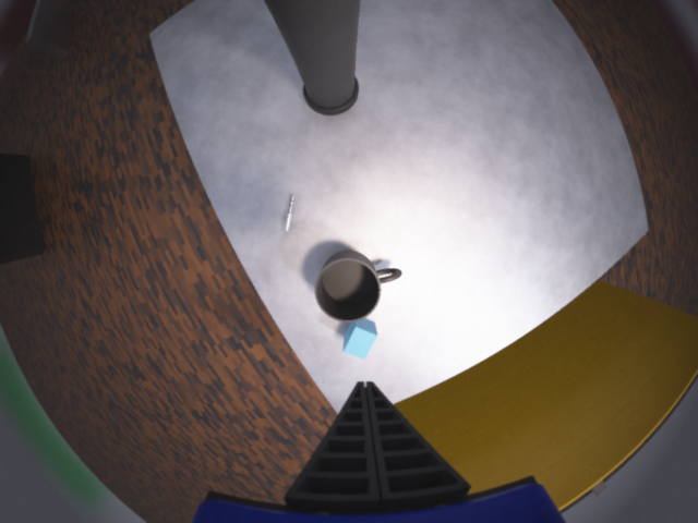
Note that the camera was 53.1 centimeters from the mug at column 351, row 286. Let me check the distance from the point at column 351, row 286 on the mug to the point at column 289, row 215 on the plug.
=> About 18.1 centimeters.
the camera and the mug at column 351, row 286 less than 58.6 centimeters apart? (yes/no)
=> Yes.
